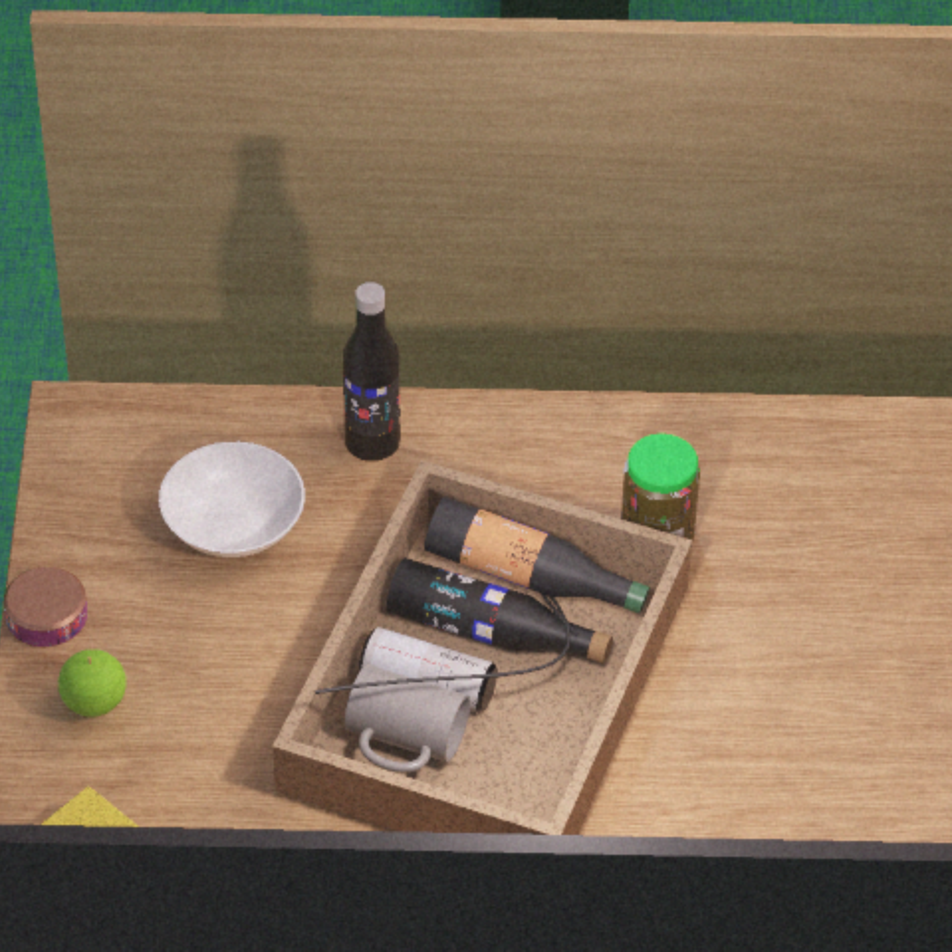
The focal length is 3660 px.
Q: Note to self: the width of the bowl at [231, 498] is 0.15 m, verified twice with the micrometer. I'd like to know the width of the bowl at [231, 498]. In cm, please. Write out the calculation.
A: Real span = 15.0 cm (given)
Answer: 15.0 cm
